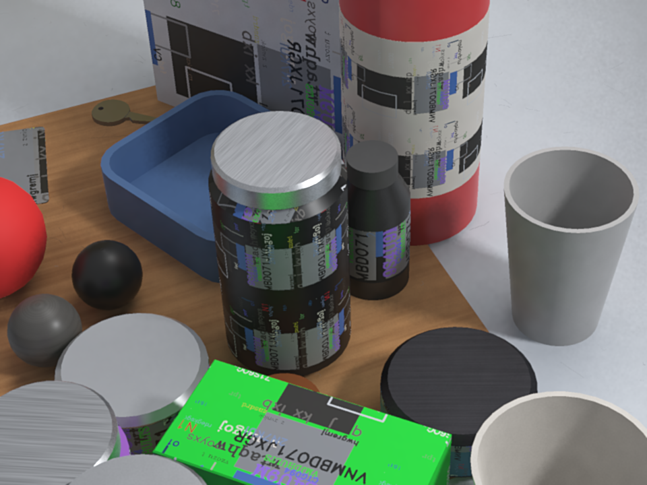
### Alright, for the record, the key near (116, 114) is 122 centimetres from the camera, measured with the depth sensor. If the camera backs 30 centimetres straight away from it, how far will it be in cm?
152 centimetres

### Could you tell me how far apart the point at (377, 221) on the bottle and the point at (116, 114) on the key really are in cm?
~35 centimetres

